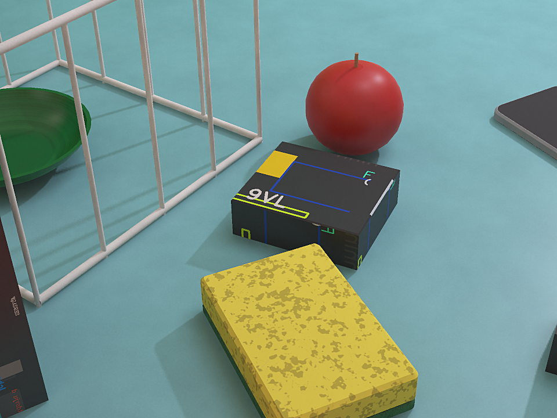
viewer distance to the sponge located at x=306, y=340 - 42.6 centimetres.
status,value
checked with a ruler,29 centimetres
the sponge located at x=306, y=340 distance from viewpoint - 29 centimetres.
